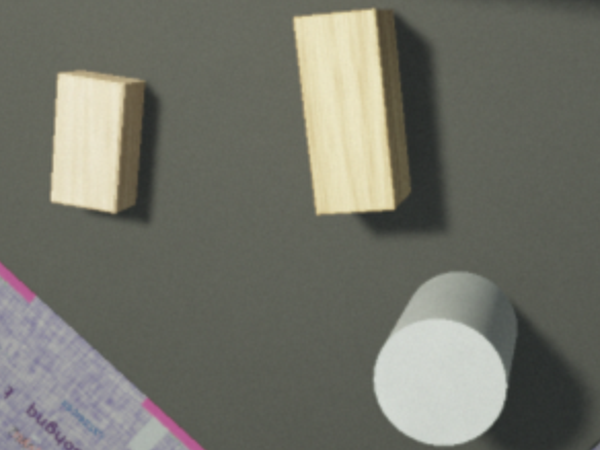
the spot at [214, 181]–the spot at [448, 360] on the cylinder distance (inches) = 5.3
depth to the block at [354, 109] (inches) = 14.3
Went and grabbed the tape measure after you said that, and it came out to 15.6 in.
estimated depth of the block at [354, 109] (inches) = 15.6
